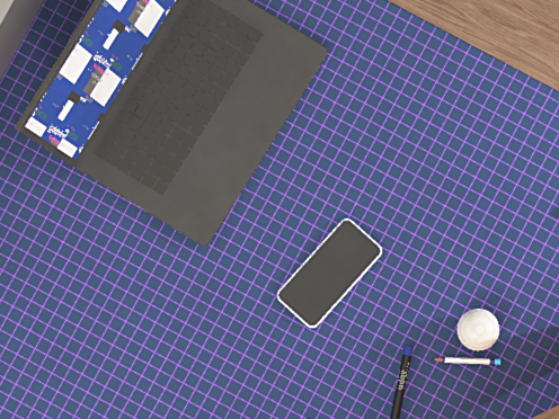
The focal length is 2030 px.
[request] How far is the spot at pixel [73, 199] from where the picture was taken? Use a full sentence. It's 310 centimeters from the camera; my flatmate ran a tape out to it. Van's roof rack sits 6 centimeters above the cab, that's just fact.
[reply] The spot at pixel [73, 199] is at a depth of 310 centimeters.
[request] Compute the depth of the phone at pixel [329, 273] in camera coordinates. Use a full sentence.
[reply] Seen from the camera, the phone at pixel [329, 273] lies at a depth of 307 centimeters.
